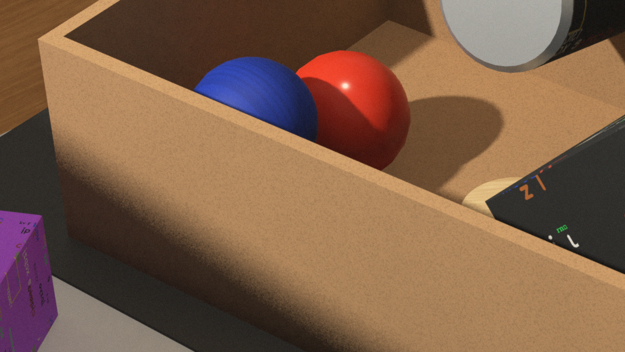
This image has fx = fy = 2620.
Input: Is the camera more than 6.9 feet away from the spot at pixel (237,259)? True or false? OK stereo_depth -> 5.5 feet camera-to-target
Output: False.
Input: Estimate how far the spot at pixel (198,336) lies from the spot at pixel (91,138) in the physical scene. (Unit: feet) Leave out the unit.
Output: 0.5
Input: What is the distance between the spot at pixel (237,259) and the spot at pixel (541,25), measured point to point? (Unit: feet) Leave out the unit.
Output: 0.8
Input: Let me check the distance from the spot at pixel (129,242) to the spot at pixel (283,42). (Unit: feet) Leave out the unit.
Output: 0.7
